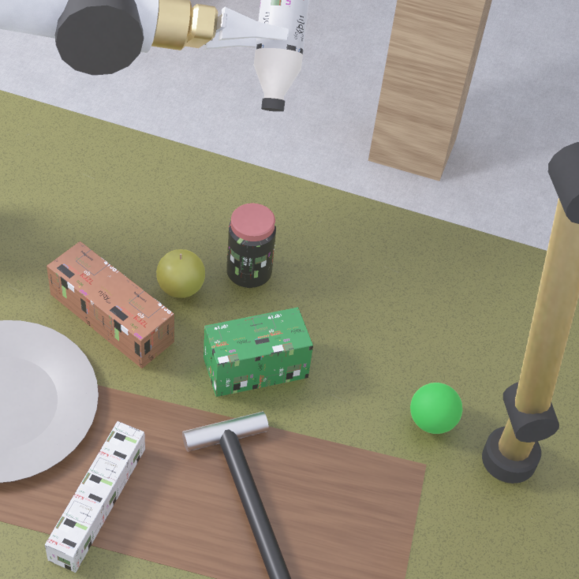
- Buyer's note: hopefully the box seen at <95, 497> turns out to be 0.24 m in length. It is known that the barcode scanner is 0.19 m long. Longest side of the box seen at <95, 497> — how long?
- Estimated 0.2 m.
